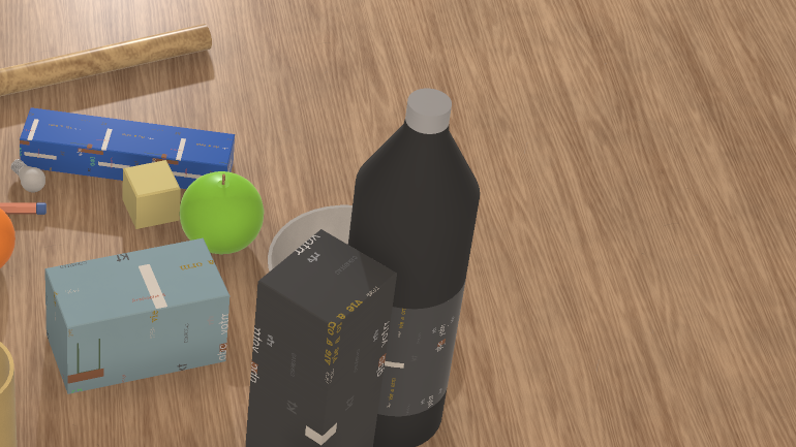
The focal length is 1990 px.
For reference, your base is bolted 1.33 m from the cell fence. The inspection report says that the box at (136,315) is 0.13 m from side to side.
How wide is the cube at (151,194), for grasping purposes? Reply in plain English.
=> The cube at (151,194) measures 0.07 m across.
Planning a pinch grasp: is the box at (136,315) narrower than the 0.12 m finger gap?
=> No
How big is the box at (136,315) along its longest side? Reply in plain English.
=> The true length of the box at (136,315), not its pixel size, is 0.2 m.
